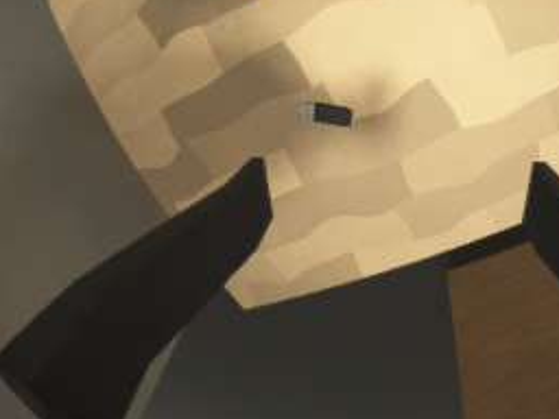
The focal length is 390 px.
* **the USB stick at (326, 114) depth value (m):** 0.31
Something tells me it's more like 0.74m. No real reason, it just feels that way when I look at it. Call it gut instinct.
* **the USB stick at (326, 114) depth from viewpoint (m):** 0.31
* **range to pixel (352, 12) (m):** 0.26
